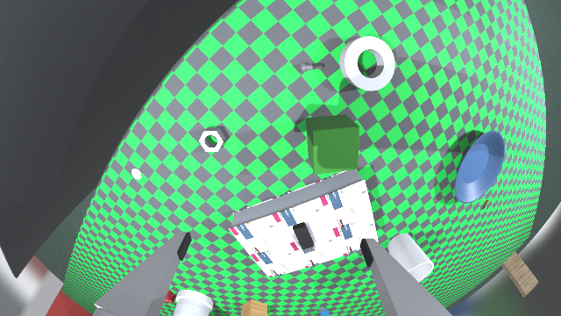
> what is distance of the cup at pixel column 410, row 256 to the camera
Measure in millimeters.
approx. 289 mm
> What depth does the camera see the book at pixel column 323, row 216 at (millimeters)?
approx. 270 mm
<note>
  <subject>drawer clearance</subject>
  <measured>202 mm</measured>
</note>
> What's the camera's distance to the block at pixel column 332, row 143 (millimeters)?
approx. 214 mm
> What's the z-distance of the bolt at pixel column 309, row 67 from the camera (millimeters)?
approx. 220 mm
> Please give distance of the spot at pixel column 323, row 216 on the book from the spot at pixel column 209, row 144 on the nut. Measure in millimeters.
approx. 168 mm
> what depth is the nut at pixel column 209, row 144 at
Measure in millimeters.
approx. 255 mm
